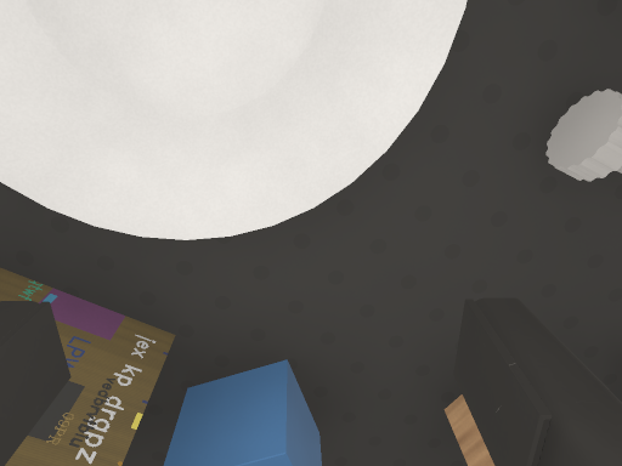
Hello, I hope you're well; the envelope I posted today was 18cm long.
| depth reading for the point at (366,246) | 14cm. |
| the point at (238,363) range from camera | 16cm. |
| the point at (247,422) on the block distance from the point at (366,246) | 7cm. |
